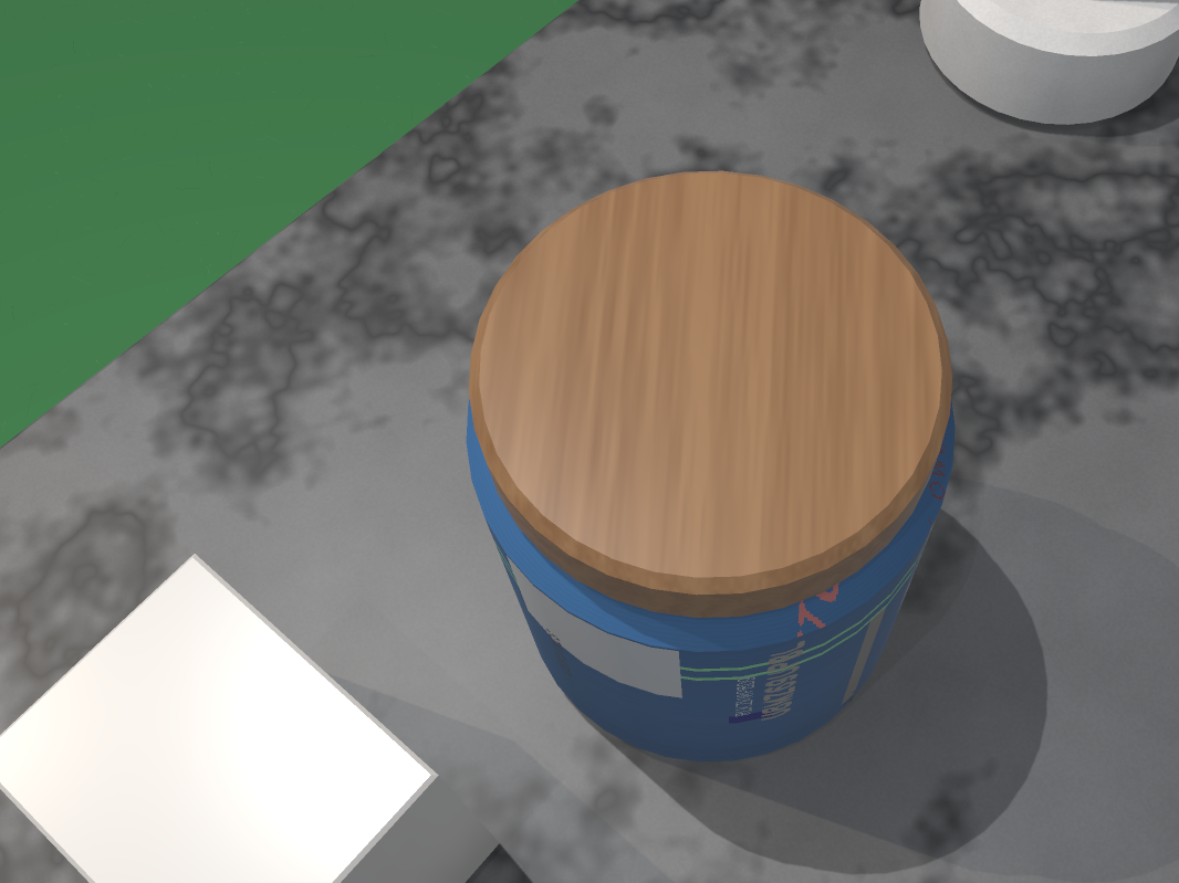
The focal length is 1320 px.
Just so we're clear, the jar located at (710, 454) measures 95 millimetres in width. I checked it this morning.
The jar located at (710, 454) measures 95 millimetres across.
